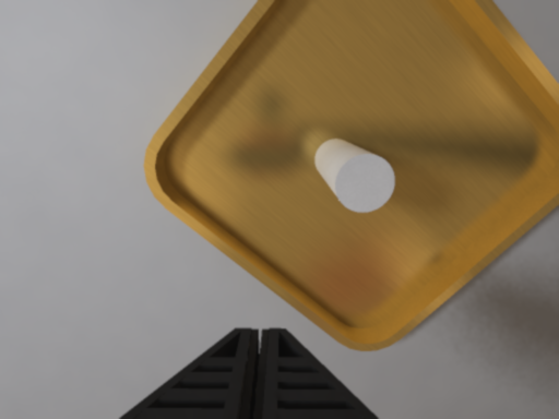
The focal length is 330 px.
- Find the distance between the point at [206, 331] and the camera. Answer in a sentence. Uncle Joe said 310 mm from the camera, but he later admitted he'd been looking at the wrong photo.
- I'd estimate 259 mm.
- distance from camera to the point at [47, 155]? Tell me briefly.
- About 216 mm.
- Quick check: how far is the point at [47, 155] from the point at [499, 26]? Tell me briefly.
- roughly 283 mm
